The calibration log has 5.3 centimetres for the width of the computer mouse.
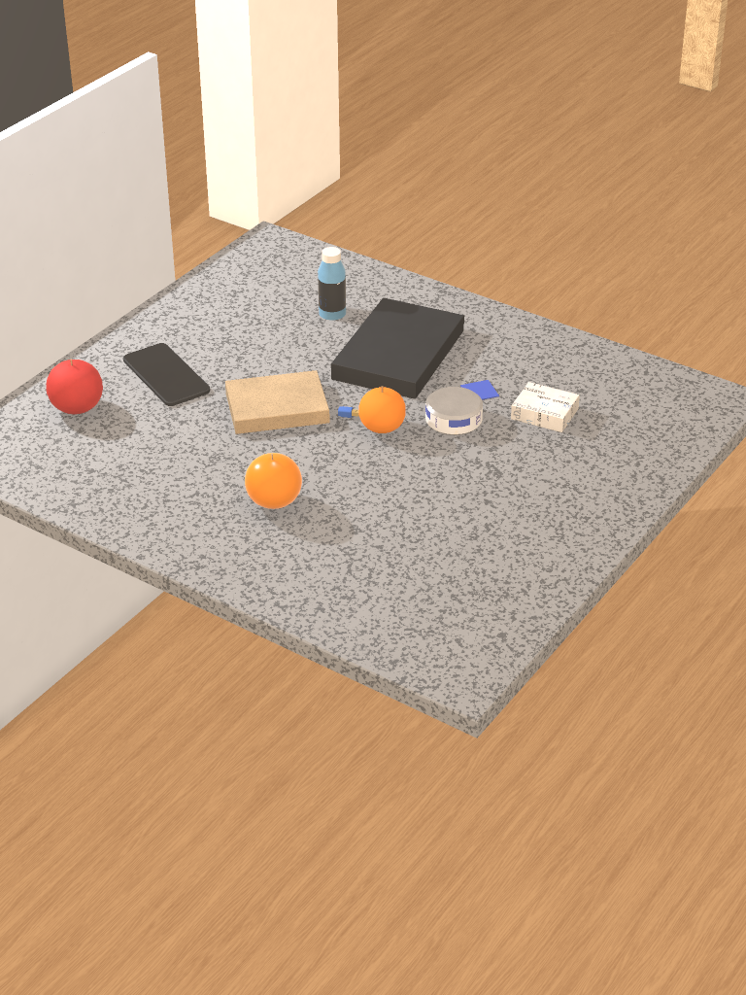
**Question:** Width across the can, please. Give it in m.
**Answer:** About 0.08 meters.

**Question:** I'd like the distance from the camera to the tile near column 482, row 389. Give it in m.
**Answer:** Looks like 2.83 meters.

